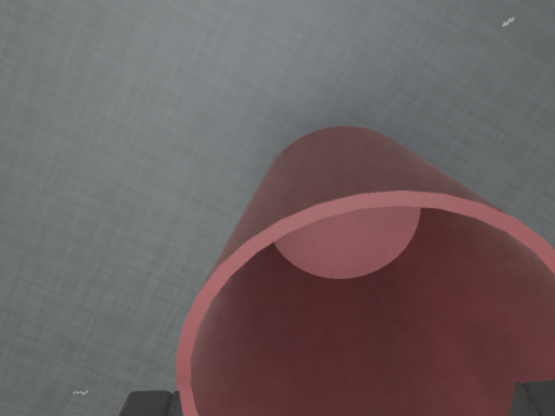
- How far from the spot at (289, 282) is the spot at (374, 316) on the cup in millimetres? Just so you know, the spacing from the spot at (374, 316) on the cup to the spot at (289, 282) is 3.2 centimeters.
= 32
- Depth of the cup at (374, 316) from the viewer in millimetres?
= 185
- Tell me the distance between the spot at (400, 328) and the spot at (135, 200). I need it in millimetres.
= 103
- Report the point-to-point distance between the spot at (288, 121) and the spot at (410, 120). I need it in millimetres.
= 42
